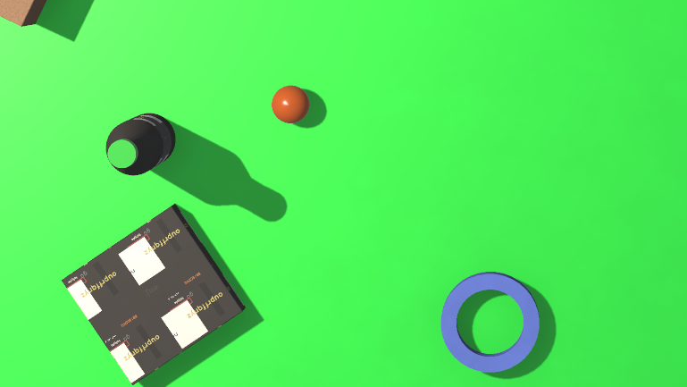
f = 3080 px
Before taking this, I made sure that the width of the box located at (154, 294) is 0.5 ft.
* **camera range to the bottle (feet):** 10.8
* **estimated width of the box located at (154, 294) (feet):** 0.5
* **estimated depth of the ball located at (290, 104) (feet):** 11.3
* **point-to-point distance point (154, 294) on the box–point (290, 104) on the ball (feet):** 0.9
